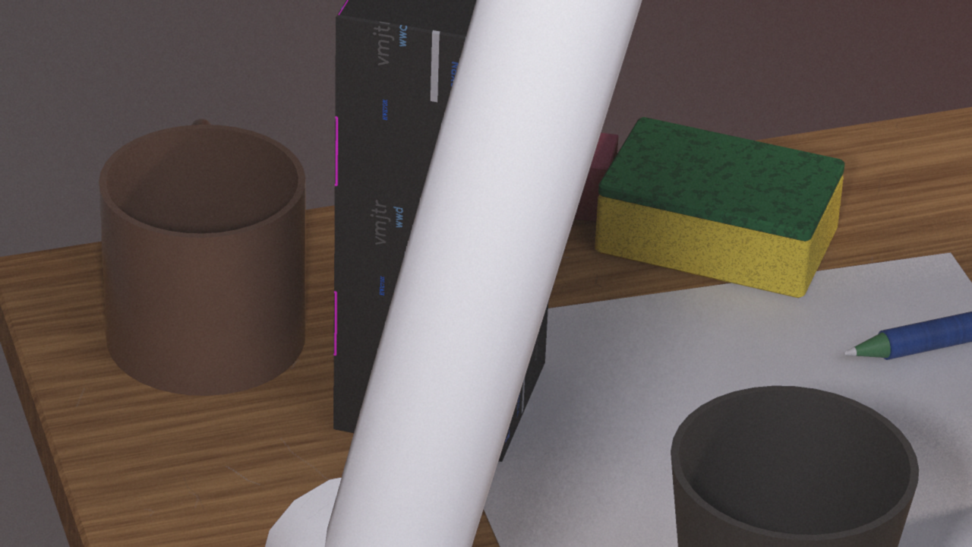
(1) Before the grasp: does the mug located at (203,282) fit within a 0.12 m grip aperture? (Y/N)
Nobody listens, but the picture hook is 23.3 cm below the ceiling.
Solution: Y.
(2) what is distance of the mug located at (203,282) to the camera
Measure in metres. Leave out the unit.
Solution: 1.27
